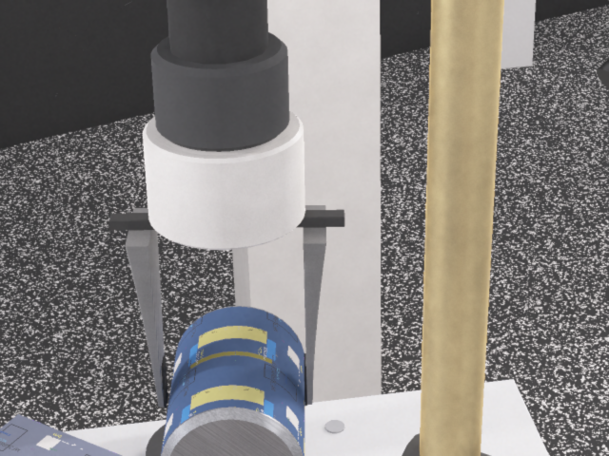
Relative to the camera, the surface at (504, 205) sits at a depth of 329.4 cm.
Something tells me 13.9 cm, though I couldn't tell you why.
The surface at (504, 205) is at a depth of 329.4 cm.
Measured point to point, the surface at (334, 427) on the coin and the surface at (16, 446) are 29.1 cm apart.
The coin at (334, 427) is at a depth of 137.9 cm.
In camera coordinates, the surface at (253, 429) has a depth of 76.6 cm.
